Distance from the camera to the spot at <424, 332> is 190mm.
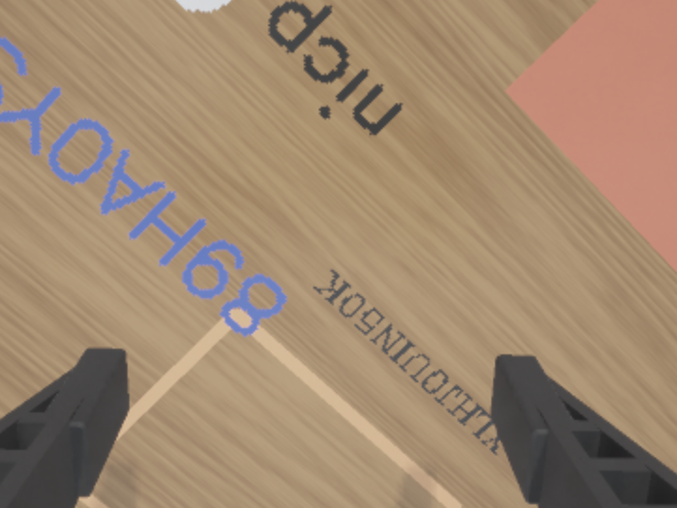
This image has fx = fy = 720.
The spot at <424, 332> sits 190mm from the camera.
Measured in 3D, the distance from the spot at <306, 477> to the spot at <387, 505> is 24mm.
